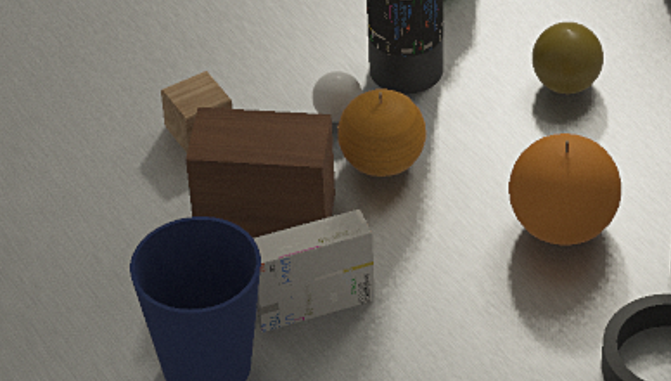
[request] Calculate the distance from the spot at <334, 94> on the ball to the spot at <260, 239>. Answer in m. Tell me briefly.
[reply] Looks like 0.2 metres.
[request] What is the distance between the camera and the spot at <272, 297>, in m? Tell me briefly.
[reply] Maybe 1.61 metres.
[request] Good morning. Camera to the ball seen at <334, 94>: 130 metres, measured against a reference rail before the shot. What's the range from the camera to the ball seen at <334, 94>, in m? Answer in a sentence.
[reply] Roughly 1.75 metres. The 130 metres figure must have the wrong number or unit.
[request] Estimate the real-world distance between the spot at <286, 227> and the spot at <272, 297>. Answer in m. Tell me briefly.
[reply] About 0.08 metres, straight-line.
